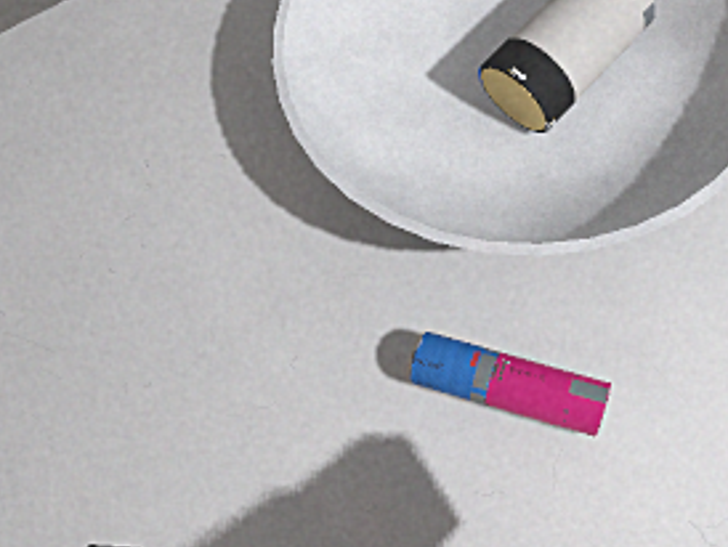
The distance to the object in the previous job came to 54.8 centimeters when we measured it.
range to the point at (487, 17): 24.7 centimeters
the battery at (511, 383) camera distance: 19.8 centimeters
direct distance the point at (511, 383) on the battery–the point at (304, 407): 5.9 centimeters
